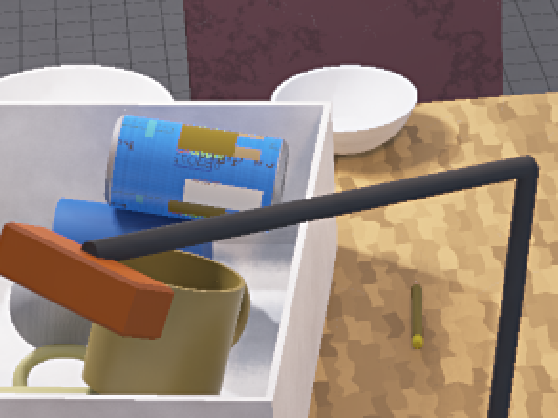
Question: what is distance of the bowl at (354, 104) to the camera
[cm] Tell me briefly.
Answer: 224 centimetres.

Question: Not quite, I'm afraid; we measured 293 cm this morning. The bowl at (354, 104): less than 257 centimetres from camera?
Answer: no

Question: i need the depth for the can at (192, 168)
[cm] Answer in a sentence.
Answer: It's 250 centimetres away.

